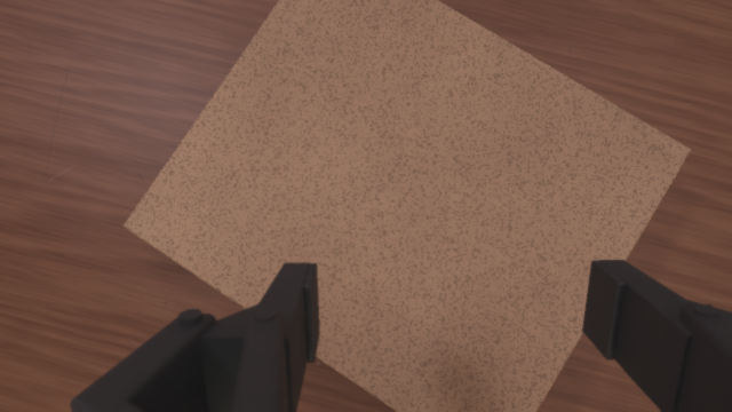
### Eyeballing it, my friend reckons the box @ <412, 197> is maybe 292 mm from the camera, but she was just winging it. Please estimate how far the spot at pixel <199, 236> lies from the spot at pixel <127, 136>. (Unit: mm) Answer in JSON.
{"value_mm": 91}

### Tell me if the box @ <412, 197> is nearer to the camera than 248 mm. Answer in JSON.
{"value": true}

